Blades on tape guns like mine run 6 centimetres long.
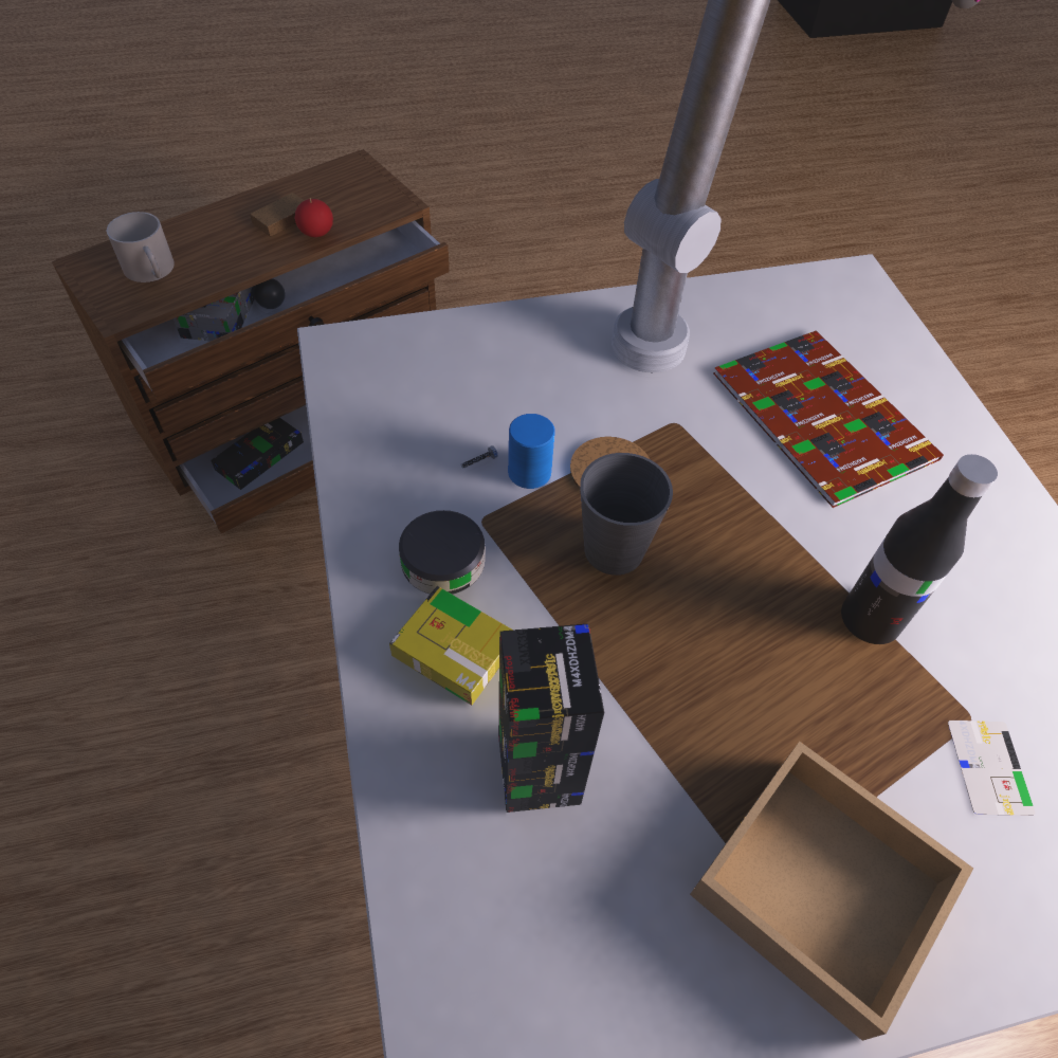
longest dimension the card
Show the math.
Distance from the camera ≈ 76.9 cm
Endpoints: (977, 720), (1004, 813)
Span in the image = √((1004 − 977)² + (813 − 720)²) = 97 px
Focal length ≈ 860 px
Real span = distance from the camera × span in the image ÷ focal length = 76.9 × 97 ÷ 860 = 8.7 cm
